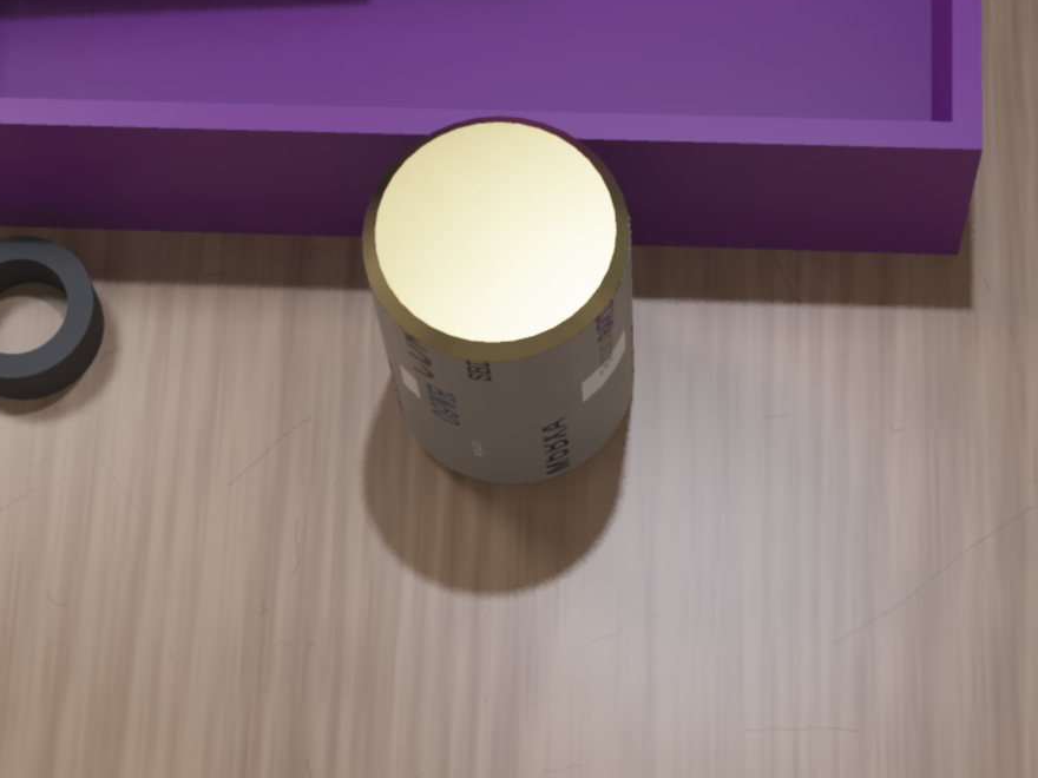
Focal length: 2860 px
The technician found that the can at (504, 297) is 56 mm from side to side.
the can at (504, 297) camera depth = 603 mm
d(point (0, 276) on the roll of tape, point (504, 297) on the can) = 155 mm
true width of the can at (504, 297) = 56 mm
